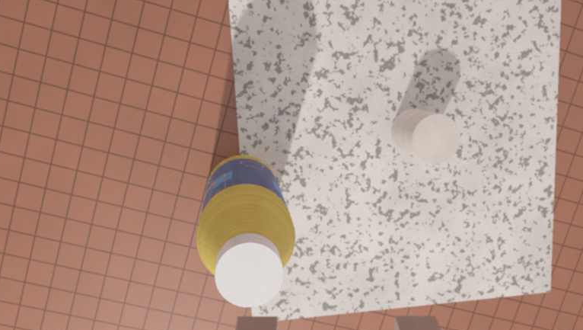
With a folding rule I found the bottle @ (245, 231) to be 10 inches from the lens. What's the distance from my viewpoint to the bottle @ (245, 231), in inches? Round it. 10
